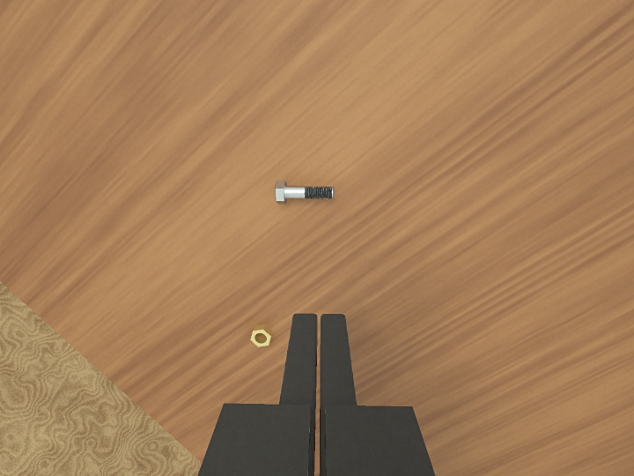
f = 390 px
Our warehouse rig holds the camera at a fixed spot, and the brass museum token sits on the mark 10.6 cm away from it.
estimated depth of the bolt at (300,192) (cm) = 16.6
